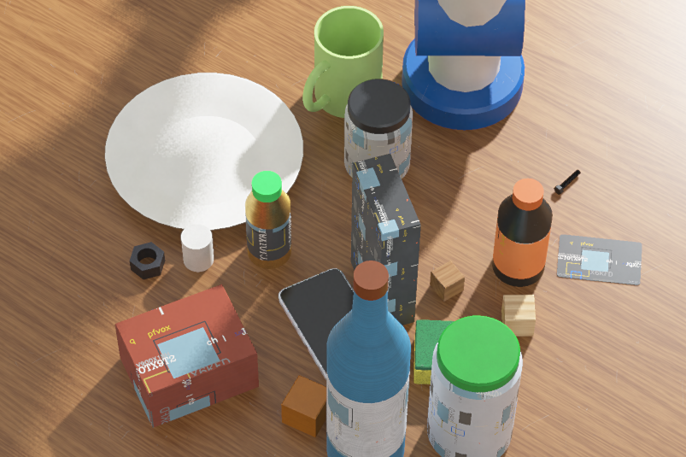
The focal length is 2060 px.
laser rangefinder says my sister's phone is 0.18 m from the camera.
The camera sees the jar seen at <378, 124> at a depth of 2.1 m.
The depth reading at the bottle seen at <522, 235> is 2.04 m.
